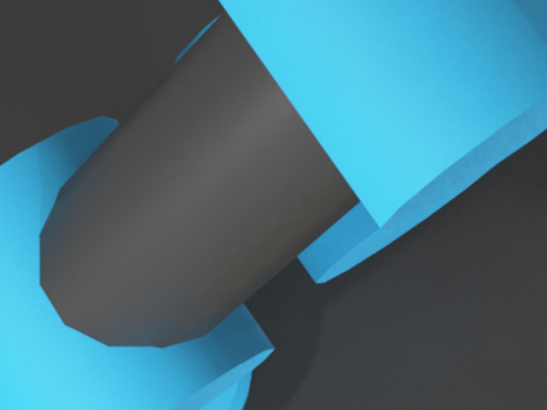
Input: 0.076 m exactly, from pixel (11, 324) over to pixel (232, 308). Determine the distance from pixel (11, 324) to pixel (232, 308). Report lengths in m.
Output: 0.076 m.
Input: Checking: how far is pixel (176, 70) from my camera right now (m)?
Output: Approximately 0.645 m.
